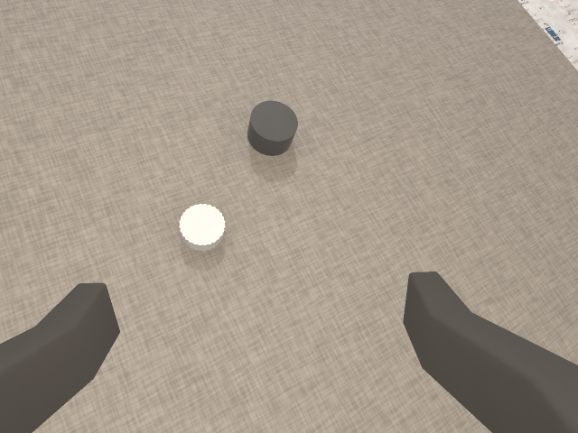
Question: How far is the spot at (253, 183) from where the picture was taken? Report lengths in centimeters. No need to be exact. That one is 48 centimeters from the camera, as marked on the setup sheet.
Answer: 48 centimeters.

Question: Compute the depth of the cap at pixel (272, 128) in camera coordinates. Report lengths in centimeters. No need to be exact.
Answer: 47 centimeters.

